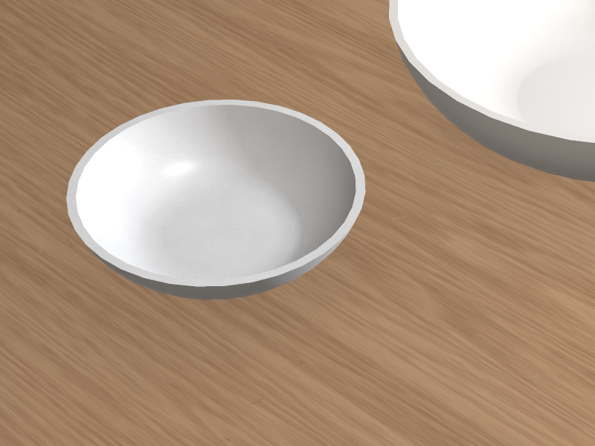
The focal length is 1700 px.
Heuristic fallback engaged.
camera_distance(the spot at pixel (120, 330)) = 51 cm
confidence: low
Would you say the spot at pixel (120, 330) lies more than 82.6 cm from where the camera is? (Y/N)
N

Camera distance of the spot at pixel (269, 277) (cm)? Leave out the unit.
50.2

